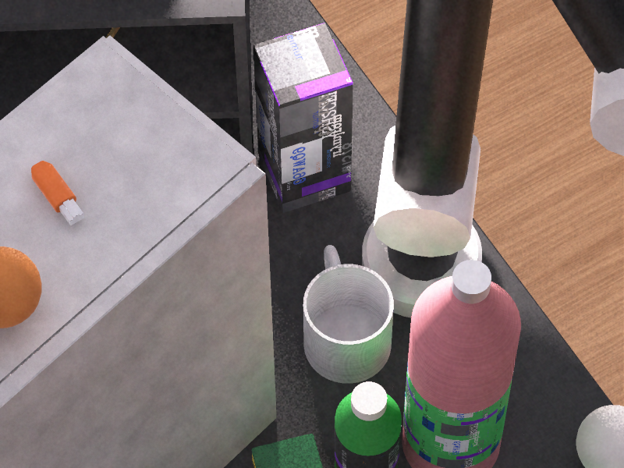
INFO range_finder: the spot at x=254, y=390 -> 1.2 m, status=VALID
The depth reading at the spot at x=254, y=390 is 1.2 m.
